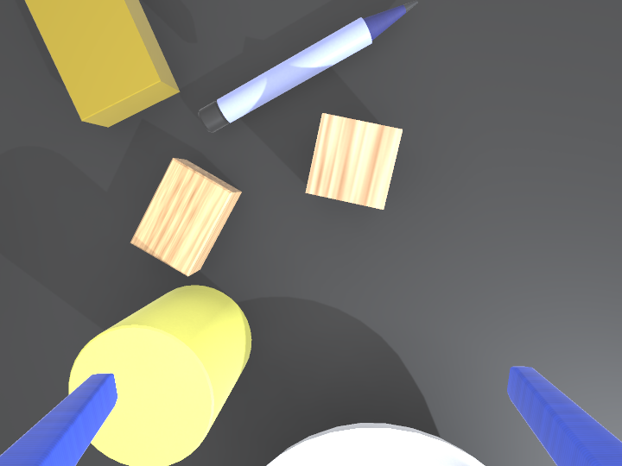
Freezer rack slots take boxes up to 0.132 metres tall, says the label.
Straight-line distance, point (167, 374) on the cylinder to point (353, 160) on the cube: 0.09 metres.
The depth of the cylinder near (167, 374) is 0.124 metres.
